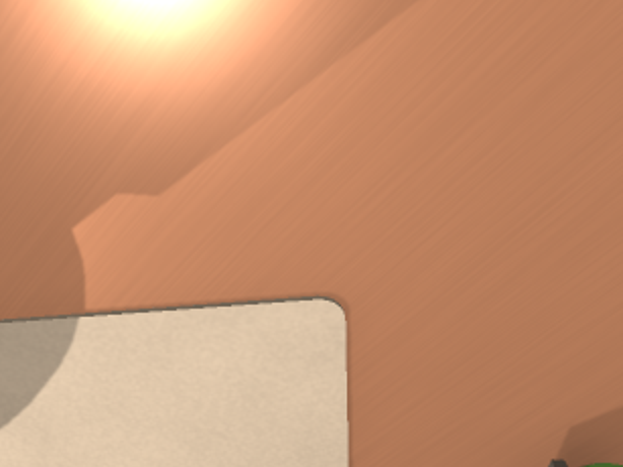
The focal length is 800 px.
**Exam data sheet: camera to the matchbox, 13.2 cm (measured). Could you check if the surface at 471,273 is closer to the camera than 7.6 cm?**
no

